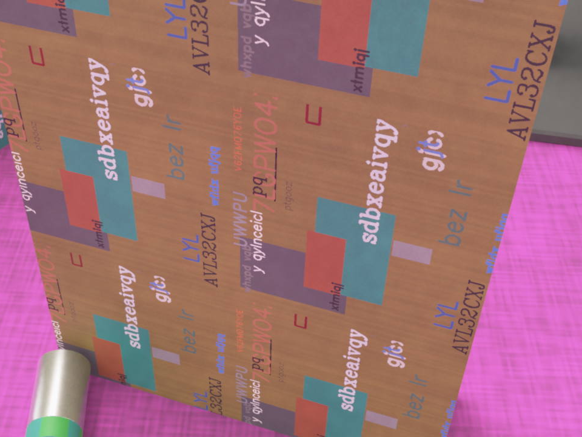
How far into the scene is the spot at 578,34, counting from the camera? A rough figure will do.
about 69cm
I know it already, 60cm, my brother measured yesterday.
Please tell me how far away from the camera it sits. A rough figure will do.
60cm
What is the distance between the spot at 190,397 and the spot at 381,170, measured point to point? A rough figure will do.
about 16cm
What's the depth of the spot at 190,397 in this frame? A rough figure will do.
about 37cm
